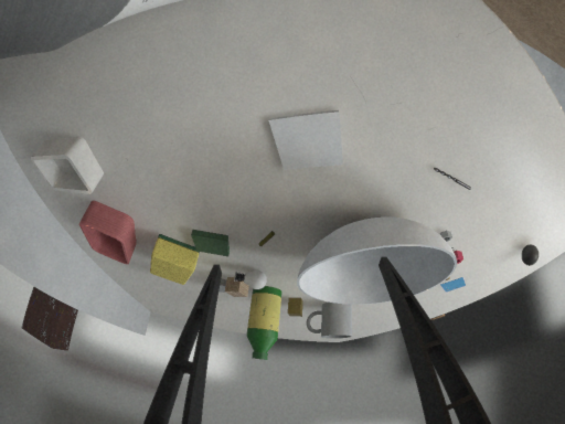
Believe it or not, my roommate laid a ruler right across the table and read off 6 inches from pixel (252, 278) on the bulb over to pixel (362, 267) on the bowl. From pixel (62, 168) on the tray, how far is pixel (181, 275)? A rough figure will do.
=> 9 inches
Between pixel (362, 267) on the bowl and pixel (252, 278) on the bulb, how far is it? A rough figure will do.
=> 6 inches
